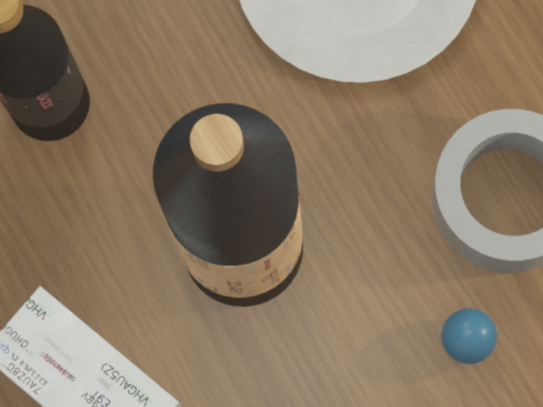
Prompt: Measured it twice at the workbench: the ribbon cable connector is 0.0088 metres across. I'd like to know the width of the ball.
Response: Approx. 0.039 metres.

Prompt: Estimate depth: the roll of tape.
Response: Approx. 1.367 metres.

